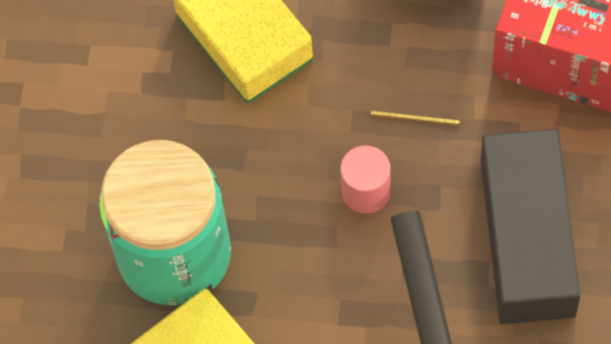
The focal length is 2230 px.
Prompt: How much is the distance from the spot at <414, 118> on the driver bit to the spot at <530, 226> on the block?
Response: 0.15 m

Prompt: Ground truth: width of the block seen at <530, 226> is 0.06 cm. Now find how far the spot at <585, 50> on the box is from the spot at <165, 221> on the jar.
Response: 0.35 m

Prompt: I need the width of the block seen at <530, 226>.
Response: I think there's been a mix-up: it looks like 0.06 m, not 0.06 cm.

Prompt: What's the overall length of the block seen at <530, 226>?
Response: 0.14 m

